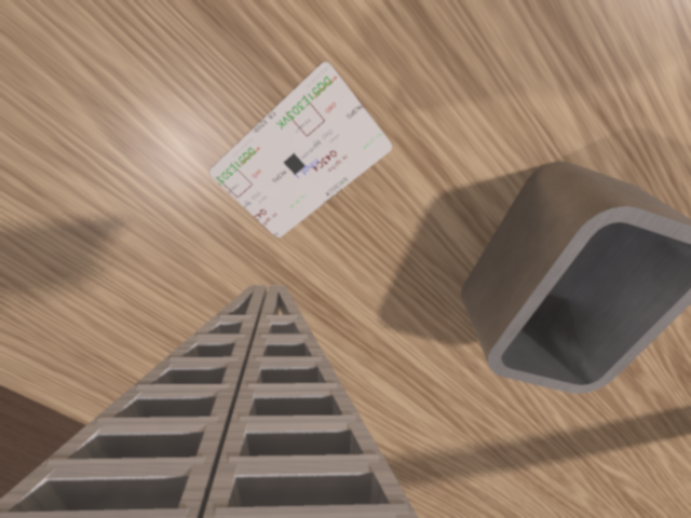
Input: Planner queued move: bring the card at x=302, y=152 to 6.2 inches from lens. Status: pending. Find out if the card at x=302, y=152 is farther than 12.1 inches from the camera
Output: no
